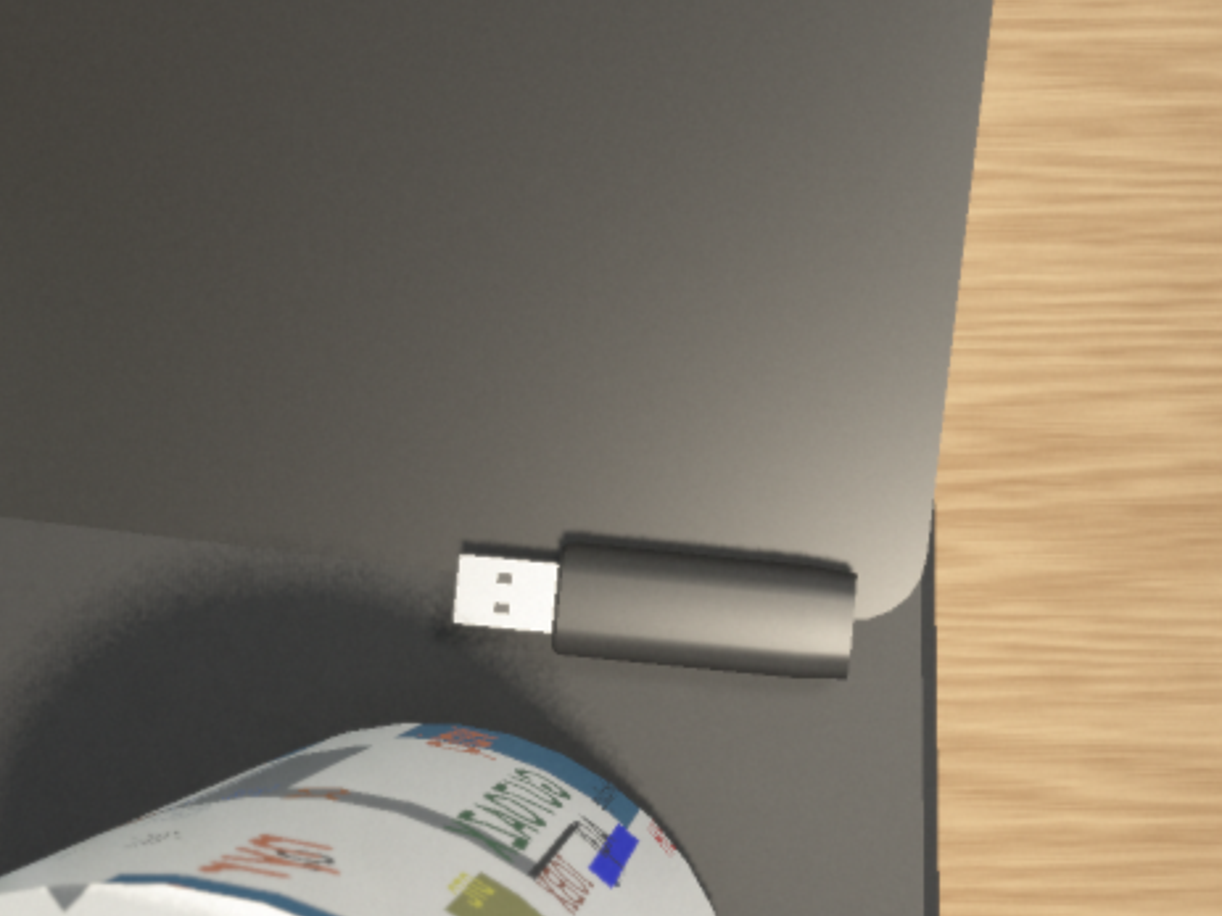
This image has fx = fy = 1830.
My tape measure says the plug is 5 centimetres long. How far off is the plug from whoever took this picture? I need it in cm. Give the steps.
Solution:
Real size = 5.0 cm, as given
Edge pixels: (458, 587), (852, 626)
Apparent size = √((852 − 458)² + (626 − 587)²) = 396 px
Distance = focal length × real size ÷ apparent size = 1830 × 5.0 ÷ 396 = 23.1 cm
